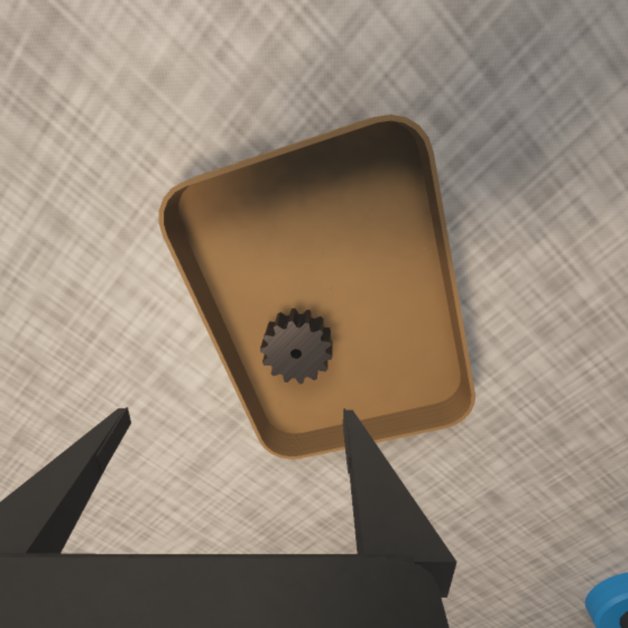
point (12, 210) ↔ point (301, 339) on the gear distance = 21.2 cm.
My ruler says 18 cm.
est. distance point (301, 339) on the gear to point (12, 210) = 18 cm.
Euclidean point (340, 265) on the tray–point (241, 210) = 6.4 cm.
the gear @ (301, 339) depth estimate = 23.8 cm.
